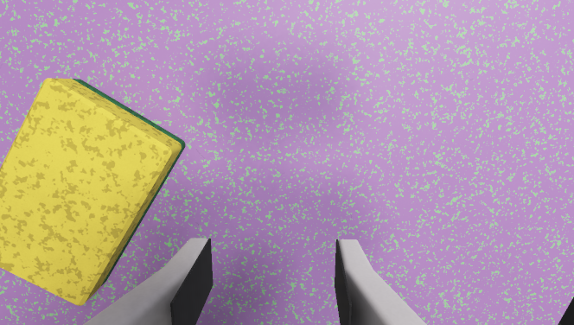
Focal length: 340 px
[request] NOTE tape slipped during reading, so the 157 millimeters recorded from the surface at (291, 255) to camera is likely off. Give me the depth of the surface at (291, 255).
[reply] 213 millimeters
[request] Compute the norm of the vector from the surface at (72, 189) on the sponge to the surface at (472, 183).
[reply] 224 millimeters
